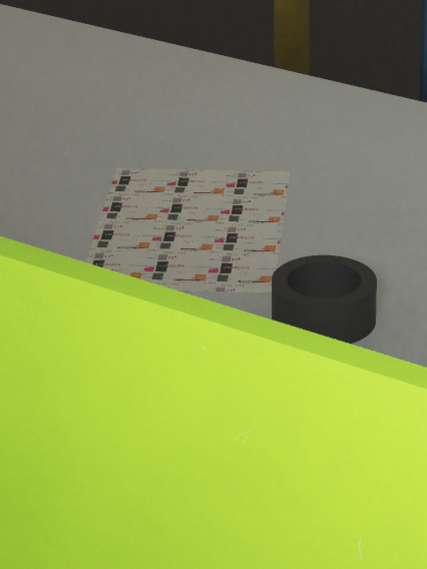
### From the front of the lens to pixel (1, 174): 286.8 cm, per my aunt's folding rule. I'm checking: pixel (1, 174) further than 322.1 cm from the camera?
no

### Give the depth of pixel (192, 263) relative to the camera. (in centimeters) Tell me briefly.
260.1 cm from the camera.

